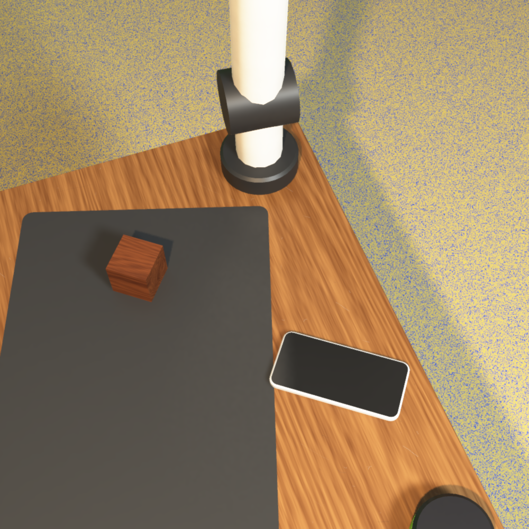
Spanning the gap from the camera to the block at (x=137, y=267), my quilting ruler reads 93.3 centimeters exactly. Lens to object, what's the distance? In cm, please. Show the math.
Depth ≈ 93.3 cm (your figure)
There's nothing to calculate: the depth is 93.3 cm.
